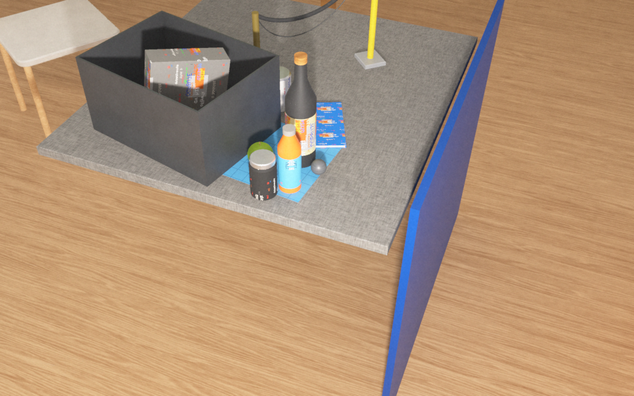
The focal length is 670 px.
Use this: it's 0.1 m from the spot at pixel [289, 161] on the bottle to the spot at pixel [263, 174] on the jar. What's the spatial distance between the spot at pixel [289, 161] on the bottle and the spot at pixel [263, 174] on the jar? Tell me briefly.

0.1 m

